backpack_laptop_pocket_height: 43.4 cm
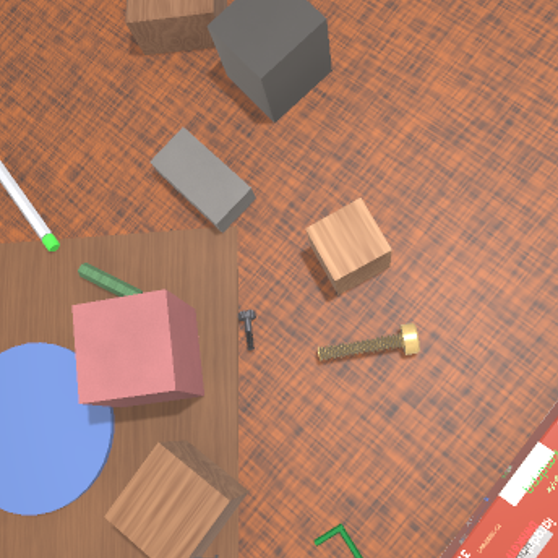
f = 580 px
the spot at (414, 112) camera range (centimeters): 32.9
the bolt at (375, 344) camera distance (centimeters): 29
